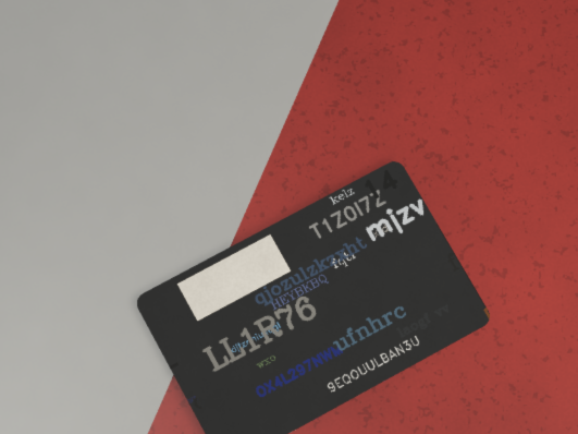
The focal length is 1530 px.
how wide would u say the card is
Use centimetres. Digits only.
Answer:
5.4
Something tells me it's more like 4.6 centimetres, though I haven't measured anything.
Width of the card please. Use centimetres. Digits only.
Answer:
5.4
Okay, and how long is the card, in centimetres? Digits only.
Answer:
8.5
